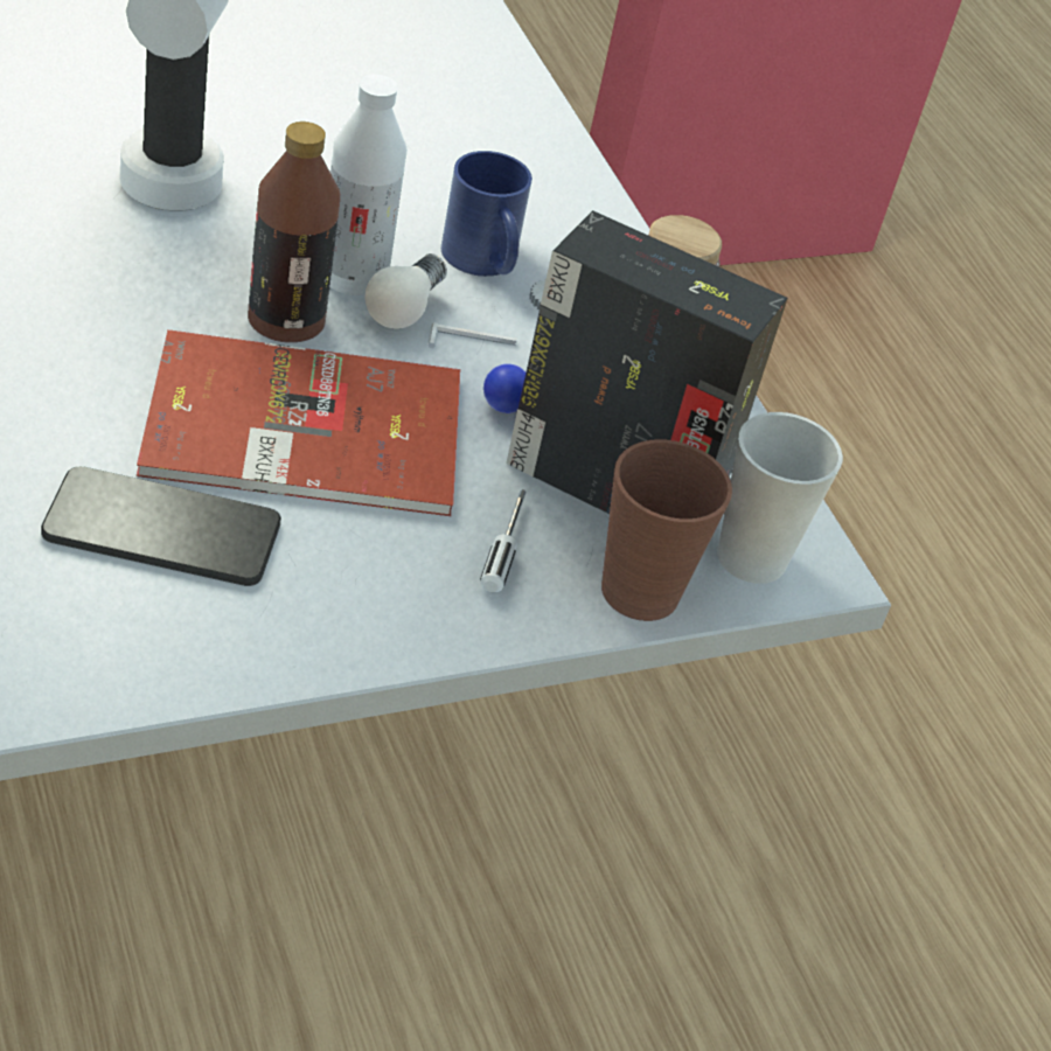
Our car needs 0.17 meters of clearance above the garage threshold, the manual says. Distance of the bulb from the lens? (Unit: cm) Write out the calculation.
True size ~ 4.5 cm
Edges: (379, 271), (427, 301)
Size in the image = sqrt((427 - 379)**2 + (301 - 271)**2) = 57 px
Focal length ~ 1940 px
Depth = focal length * true size / size in the image = 1940 * 4.5 / 57 = 153.2 cm
